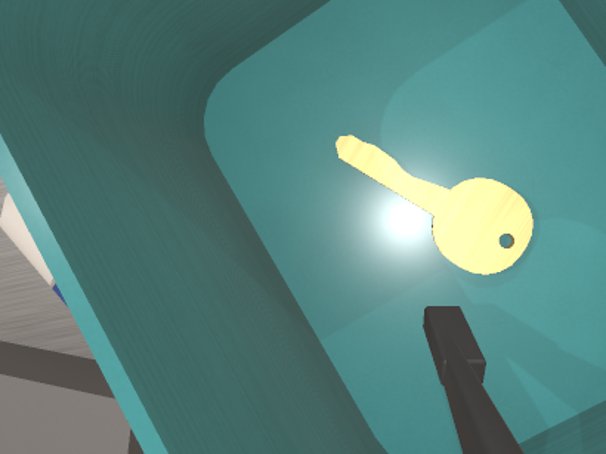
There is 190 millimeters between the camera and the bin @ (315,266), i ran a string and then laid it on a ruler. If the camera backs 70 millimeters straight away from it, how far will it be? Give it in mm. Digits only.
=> 260
